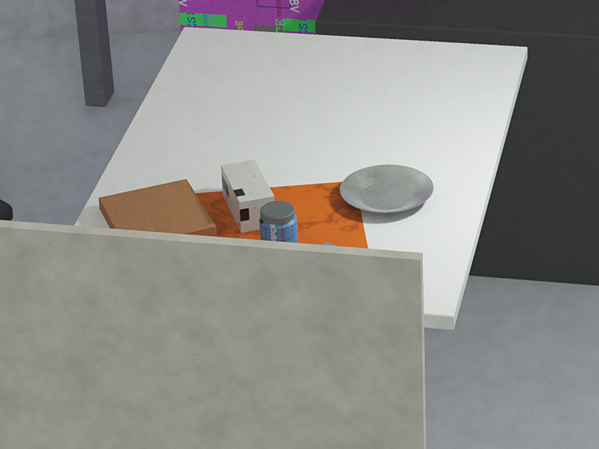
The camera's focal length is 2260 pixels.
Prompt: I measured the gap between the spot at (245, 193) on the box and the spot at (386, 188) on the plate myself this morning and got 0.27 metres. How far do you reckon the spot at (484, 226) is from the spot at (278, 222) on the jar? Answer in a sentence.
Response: The straight-line distance between the spot at (278, 222) on the jar and the spot at (484, 226) is 1.58 metres.

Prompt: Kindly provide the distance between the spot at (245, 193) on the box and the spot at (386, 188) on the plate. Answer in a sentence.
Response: The Euclidean distance from the spot at (245, 193) on the box to the spot at (386, 188) on the plate measures 0.27 metres.

